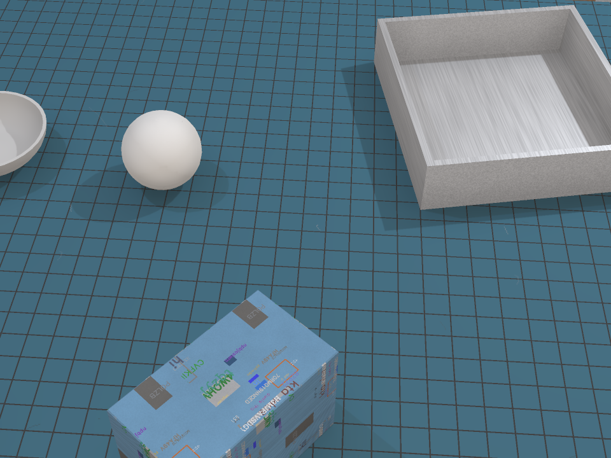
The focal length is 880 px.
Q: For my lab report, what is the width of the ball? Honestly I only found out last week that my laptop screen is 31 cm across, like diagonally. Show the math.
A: Distance from the camera ≈ 72.4 cm
Edge pixels: (133, 121), (190, 178)
Size in the image = √((190 − 133)² + (178 − 121)²) = 81 px
Actual size = distance from the camera × size in the image / focal length = 72.4 × 81 / 880 = 6.7 cm
